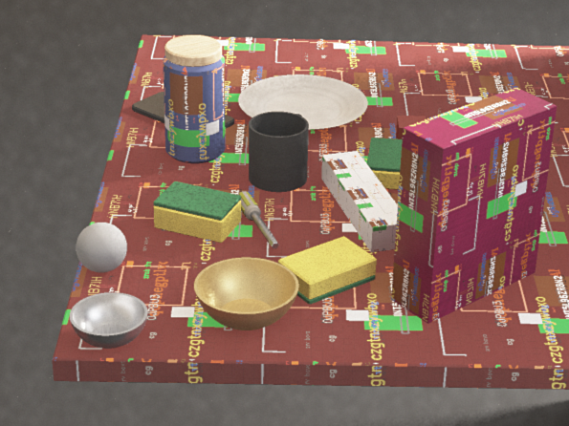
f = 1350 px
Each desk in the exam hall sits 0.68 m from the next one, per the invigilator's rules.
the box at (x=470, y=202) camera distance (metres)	1.42
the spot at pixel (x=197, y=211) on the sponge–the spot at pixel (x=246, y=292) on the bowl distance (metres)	0.15
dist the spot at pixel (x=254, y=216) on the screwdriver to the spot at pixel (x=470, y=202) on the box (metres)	0.31
